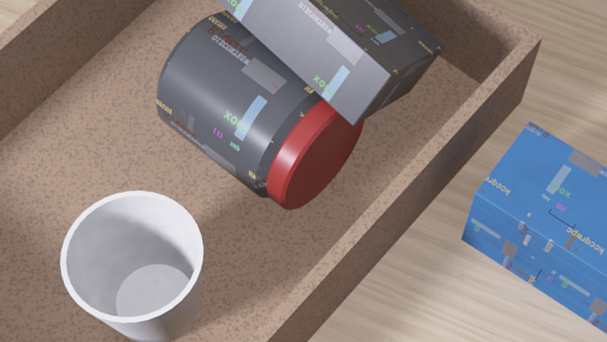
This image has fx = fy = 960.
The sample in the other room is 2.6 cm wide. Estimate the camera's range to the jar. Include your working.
True span ≈ 7.4 cm
Endpoints: (214, 161), (289, 67)
Apparent span = √((289 - 214)² + (161 - 67)²) = 120 px
Depth = focal length × true span / apparent span = 960 × 7.4 / 120 = 59.2 cm
